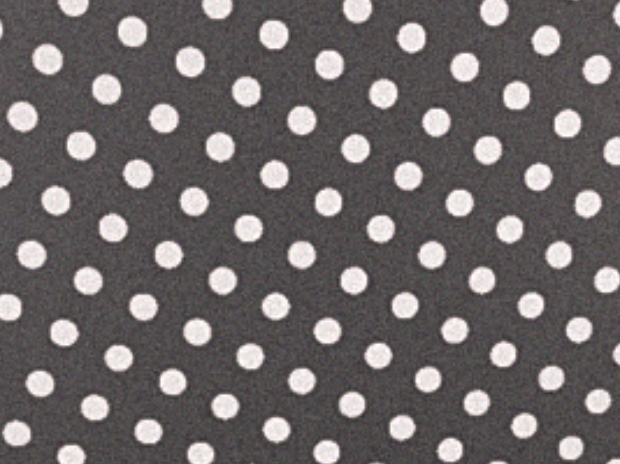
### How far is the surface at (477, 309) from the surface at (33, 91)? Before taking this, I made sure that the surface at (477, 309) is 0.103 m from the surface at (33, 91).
0.103 m

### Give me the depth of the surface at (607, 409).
0.242 m

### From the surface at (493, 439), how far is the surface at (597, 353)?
0.031 m

